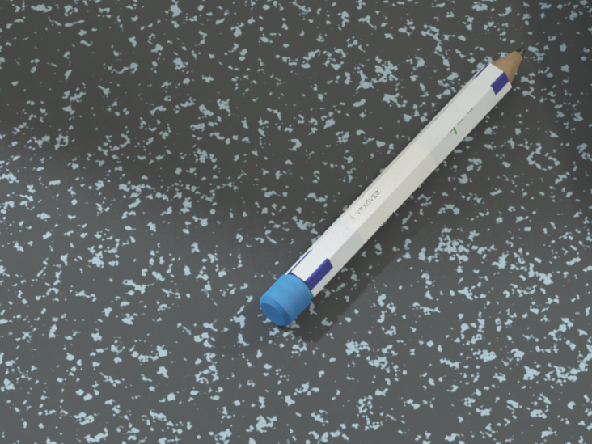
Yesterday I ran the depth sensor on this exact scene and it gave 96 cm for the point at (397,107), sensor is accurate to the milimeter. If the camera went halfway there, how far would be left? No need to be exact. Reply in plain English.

That would be 48 cm.

